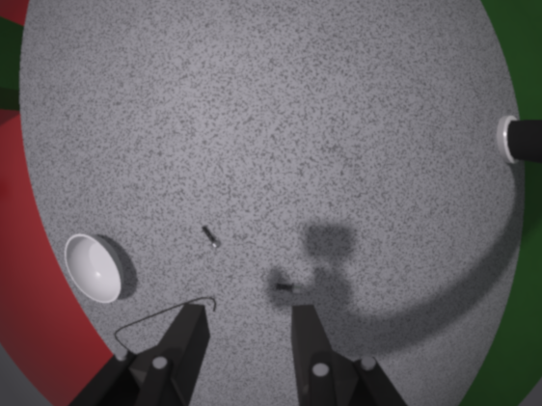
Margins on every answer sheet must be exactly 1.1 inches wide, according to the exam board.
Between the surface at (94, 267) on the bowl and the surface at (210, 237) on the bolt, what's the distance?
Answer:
Approximately 8.4 inches.
